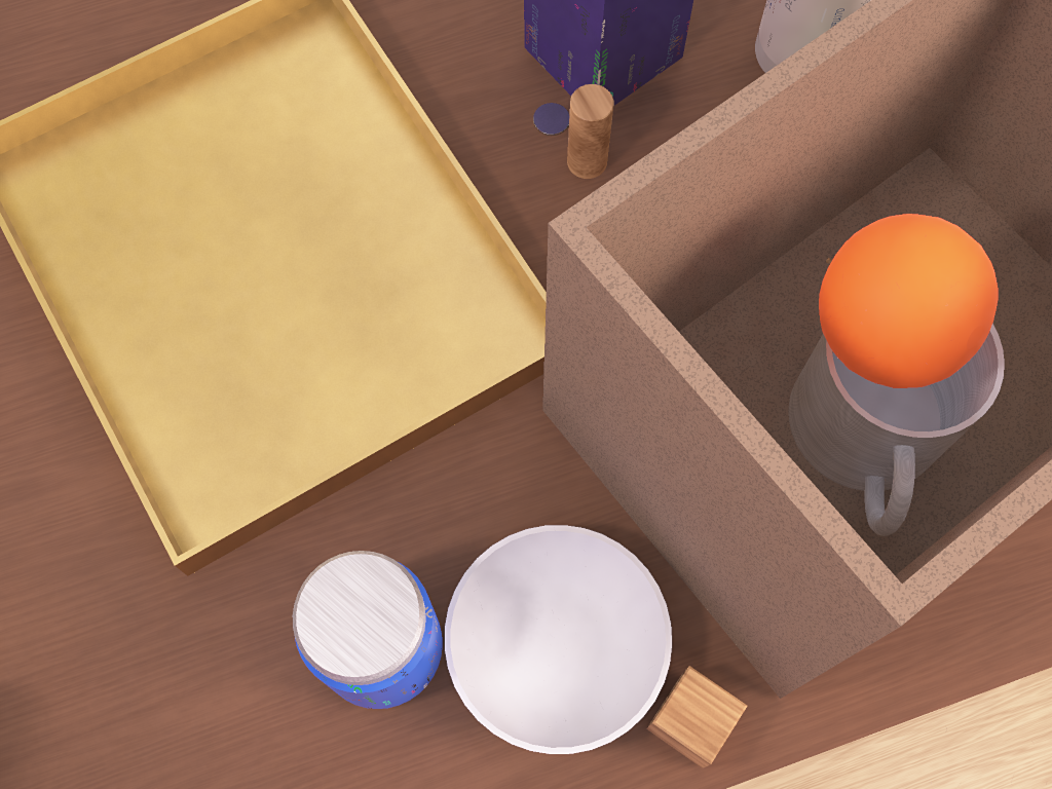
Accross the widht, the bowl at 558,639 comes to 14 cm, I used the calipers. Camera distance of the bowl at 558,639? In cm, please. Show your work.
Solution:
Actual span = 14.0 cm (as stated)
Edge pixels: (445, 639), (671, 639)
Apparent span = 671 − 445 = 226 px
Focal length ≈ 1220 px
Depth = focal length × actual span / apparent span = 1220 × 14.0 / 226 = 75.6 cm
